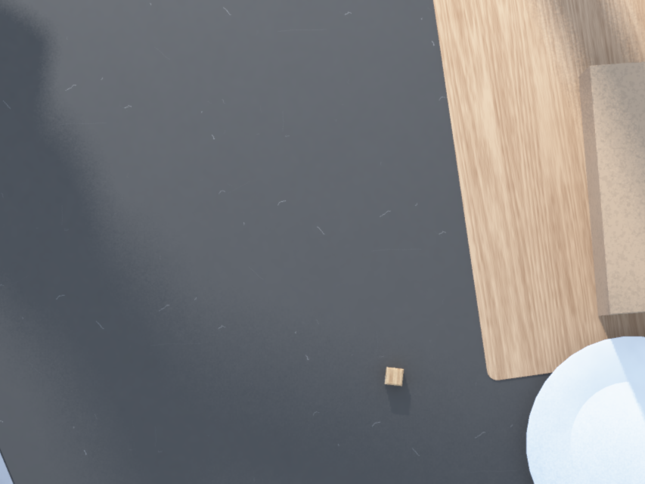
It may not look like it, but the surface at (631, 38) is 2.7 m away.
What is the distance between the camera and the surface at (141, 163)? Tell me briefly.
2.69 m from the camera.
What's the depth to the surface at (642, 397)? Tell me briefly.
Depth: 2.67 m.
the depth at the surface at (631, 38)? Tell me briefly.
The camera is 2.7 m from the surface at (631, 38).
